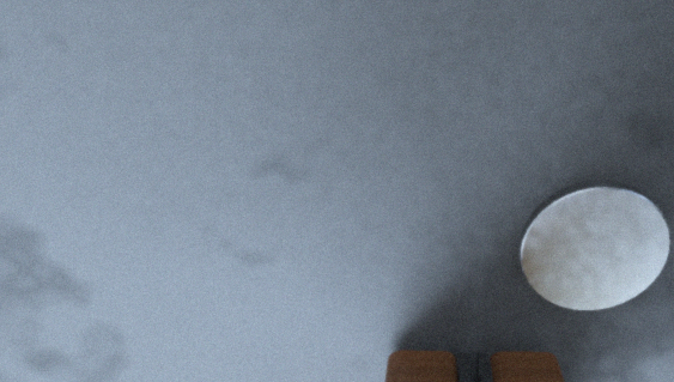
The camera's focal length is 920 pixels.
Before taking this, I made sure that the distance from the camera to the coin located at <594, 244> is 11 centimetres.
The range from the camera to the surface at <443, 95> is 10.3 centimetres.
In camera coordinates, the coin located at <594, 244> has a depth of 11 centimetres.
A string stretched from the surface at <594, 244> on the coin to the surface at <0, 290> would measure 7.4 centimetres.
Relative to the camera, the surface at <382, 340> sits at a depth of 12.1 centimetres.
